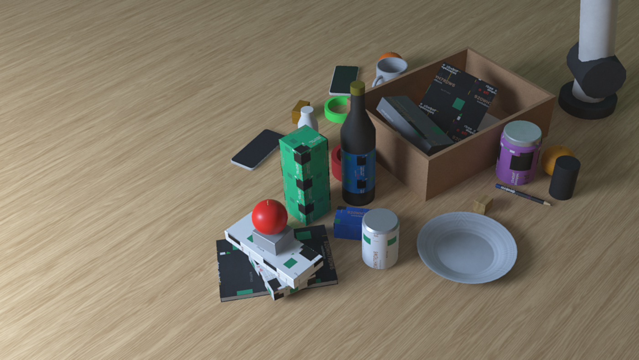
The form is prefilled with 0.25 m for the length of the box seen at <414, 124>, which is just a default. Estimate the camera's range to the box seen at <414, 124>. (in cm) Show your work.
Real size ≈ 18.9 cm
Edge pixels: (385, 97), (440, 151)
Size in pixels = √((440 - 385)² + (151 - 97)²) = 77 px
Focal length ≈ 690 px
Distance = focal length · real size / size in pixels = 690 · 18.9 / 77 = 169.4 cm
